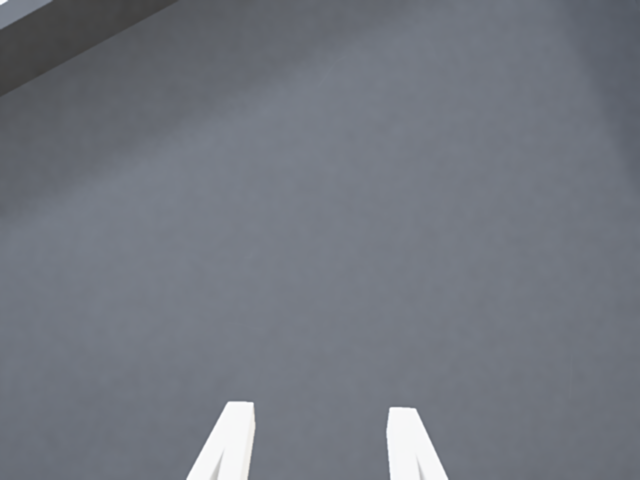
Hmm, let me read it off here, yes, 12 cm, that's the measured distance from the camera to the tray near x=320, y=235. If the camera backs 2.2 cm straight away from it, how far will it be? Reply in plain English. Going by the figure you gave, it's 14.2 cm.
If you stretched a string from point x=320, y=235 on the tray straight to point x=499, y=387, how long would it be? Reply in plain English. Straight line: 5.3 cm.
